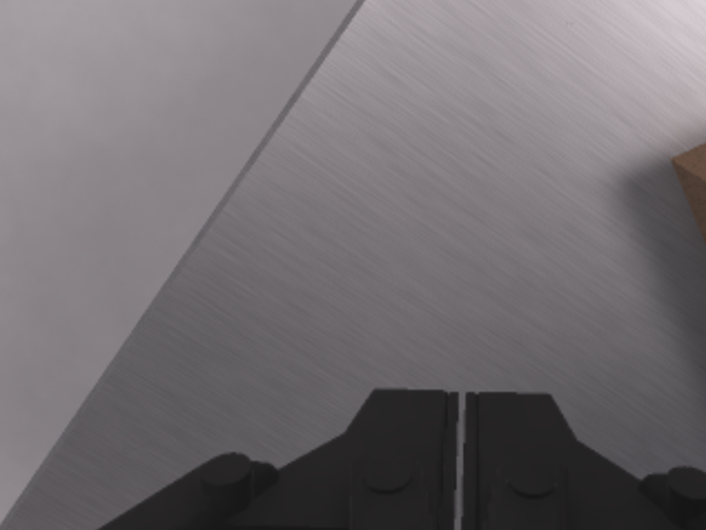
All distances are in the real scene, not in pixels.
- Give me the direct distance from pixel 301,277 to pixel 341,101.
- 5 cm
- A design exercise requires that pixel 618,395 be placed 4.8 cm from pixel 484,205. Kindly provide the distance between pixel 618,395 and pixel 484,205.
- 7 cm
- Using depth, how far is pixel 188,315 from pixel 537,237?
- 10 cm
